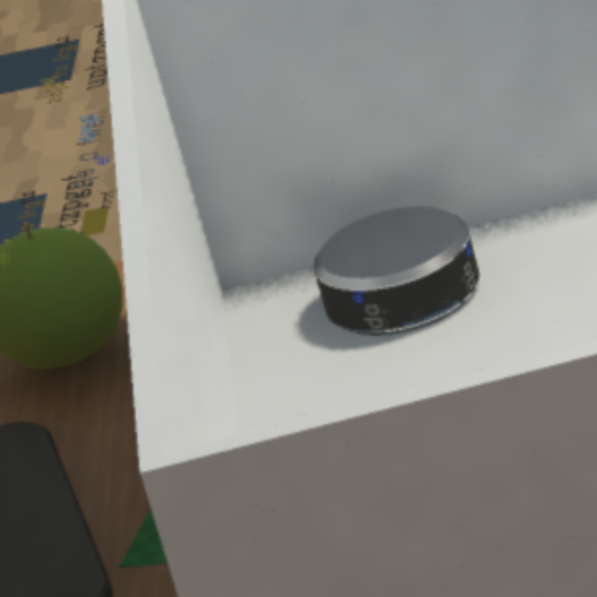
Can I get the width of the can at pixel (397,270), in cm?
8
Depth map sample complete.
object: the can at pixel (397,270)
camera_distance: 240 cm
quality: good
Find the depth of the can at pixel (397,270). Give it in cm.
240
